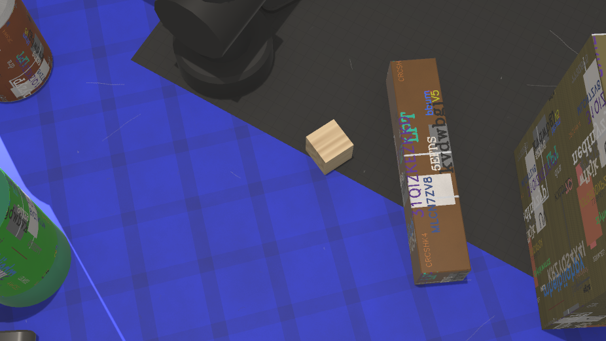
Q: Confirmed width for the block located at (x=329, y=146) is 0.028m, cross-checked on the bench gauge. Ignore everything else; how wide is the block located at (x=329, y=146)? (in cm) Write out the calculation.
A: True size ≈ 2.8 cm, as given
No estimate is needed, so the answer is 2.8 cm.
